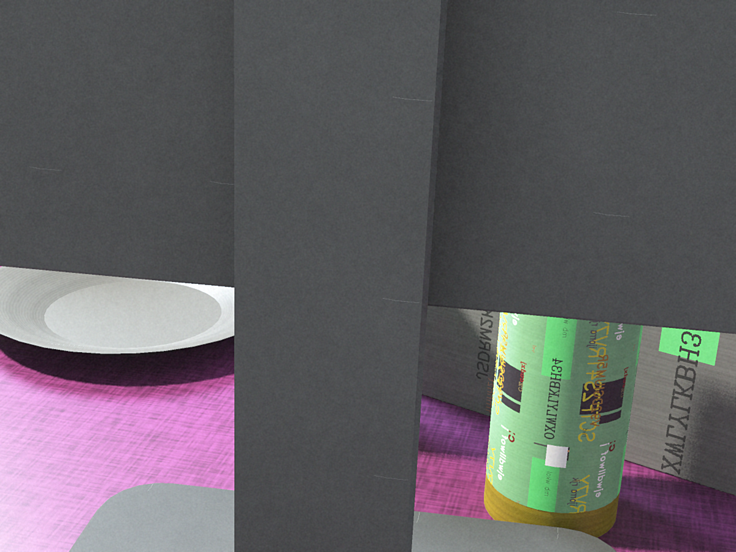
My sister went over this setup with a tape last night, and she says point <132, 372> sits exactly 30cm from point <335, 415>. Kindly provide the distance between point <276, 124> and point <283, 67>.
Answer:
1.6cm
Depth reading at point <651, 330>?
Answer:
51.6cm
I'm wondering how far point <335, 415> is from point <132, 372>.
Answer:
30cm
